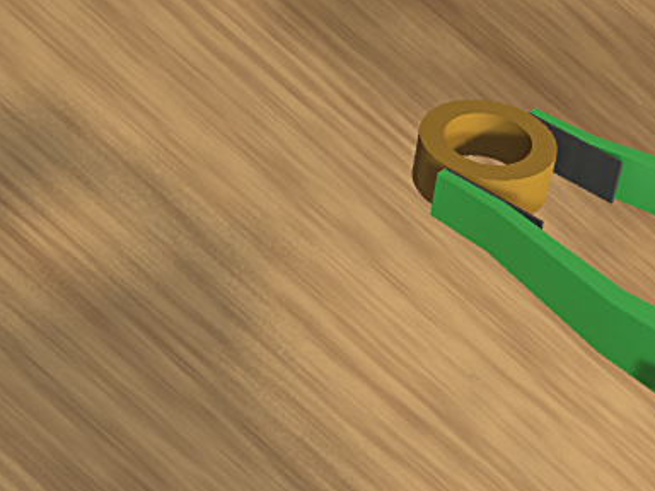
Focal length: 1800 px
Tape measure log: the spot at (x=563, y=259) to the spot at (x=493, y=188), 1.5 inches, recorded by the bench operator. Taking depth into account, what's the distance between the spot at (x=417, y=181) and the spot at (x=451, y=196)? about 0.8 inches
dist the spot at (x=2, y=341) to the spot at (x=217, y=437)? about 3.3 inches
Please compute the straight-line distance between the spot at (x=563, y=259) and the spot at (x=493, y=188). 1.5 inches
